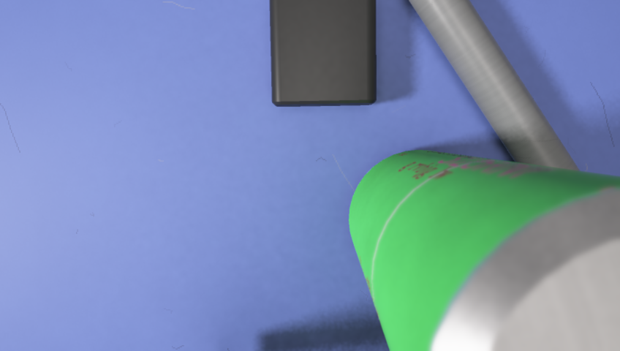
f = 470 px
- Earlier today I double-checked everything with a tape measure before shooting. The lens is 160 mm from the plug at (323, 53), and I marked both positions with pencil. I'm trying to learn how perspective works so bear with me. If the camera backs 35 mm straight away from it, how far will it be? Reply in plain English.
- That comes to 195 mm.
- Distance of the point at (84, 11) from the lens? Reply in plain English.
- The depth is 175 mm.
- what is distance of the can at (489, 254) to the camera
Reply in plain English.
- The depth is 53 mm.
